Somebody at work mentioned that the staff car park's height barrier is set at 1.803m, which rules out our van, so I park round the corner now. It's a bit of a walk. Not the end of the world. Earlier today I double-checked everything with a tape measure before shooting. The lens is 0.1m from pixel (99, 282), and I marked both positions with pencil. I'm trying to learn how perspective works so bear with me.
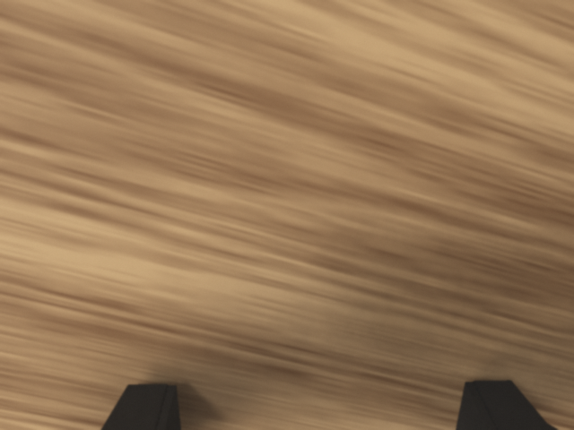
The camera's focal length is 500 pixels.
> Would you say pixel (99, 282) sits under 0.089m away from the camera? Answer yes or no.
No.
